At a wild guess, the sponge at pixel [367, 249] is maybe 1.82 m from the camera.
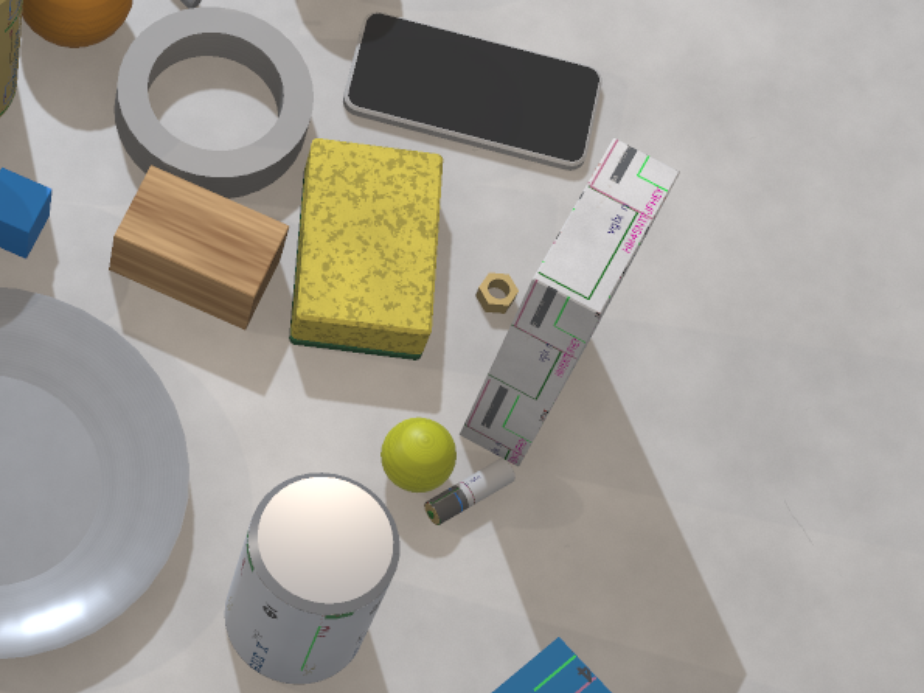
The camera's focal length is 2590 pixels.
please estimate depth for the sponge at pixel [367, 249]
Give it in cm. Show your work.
True size: about 7.4 cm
Edge pixels: (299, 243), (435, 255)
Apparent size = sqrt((435 - 299)^2 + (255 - 243)^2) = 137 px
Depth = focal length * true size / apparent size = 2590 * 7.4 / 137 = 139.9 cm
